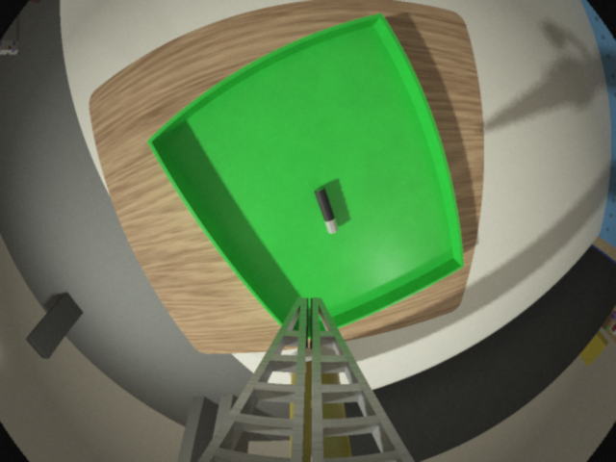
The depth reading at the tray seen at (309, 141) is 0.187 m.
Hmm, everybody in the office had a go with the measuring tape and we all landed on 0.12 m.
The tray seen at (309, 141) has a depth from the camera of 0.12 m.
